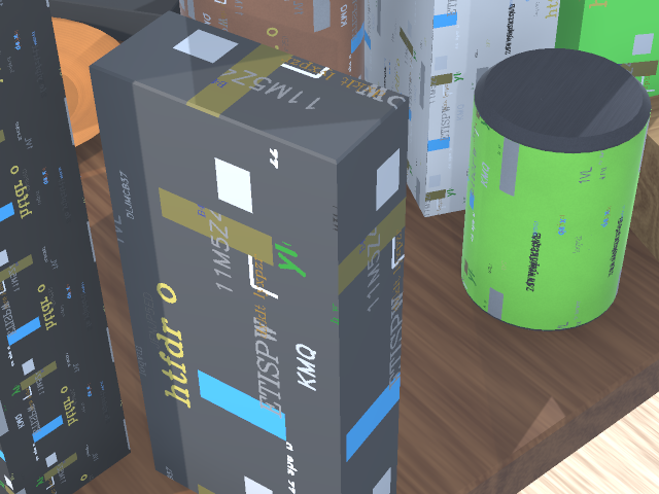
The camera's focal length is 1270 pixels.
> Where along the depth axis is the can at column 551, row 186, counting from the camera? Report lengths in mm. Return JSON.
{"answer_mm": 522}
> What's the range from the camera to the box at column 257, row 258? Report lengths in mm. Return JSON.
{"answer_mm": 401}
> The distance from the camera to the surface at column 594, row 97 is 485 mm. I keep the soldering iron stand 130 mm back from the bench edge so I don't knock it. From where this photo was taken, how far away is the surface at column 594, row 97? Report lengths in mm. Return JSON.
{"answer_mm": 485}
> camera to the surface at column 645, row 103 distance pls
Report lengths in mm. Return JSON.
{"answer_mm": 483}
